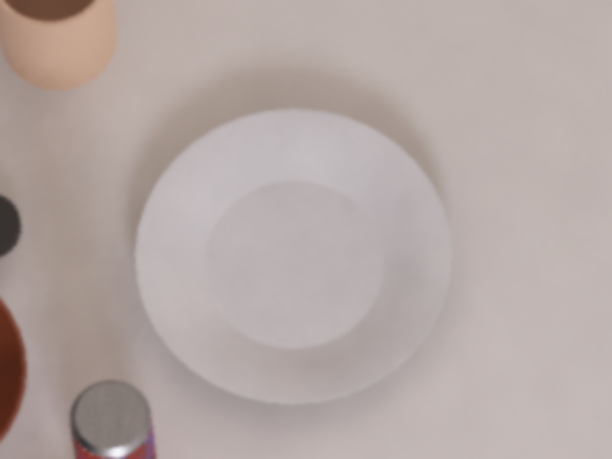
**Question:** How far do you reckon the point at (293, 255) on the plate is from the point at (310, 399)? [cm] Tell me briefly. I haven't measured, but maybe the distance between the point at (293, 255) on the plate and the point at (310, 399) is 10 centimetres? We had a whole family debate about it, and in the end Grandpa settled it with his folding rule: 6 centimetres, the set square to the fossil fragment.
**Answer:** Around 11 centimetres, point to point.

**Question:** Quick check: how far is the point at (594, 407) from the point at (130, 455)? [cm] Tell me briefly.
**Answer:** ~34 centimetres

